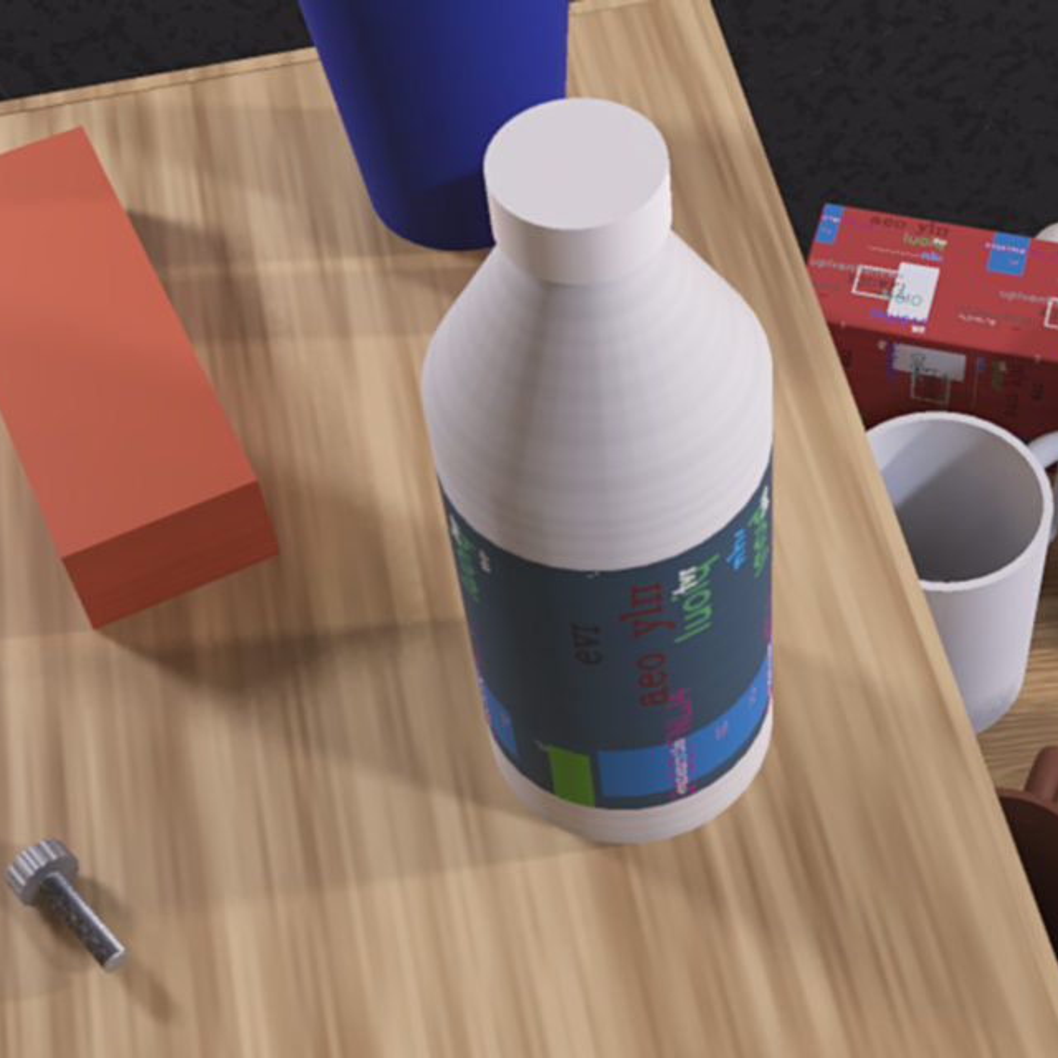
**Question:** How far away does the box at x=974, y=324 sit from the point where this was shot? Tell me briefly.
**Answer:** It's 0.823 meters away.

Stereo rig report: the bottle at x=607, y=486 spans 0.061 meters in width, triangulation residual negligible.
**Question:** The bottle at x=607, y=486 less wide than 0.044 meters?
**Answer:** Nope

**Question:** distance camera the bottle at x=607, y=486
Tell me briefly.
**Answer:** It's 0.378 meters away.

